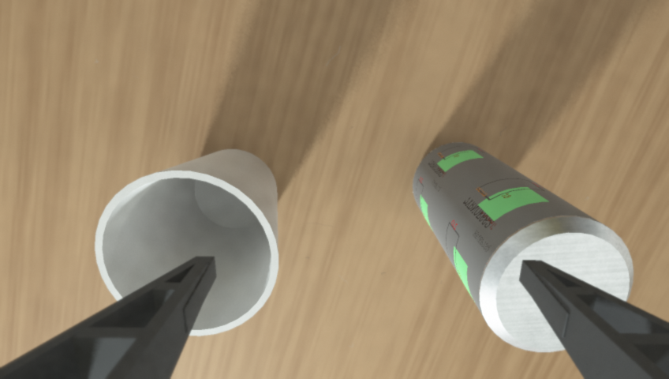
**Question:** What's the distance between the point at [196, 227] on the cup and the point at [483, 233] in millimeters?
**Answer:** about 171mm

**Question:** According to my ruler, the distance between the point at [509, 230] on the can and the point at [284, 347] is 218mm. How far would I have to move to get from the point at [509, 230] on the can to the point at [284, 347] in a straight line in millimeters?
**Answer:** 218mm

